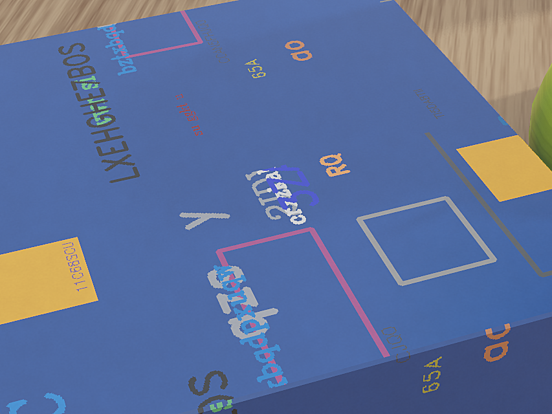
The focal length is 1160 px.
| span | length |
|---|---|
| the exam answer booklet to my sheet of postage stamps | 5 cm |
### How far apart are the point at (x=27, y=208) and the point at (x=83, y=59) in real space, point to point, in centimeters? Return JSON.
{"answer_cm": 7.9}

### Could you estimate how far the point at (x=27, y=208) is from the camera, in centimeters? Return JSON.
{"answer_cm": 31.4}

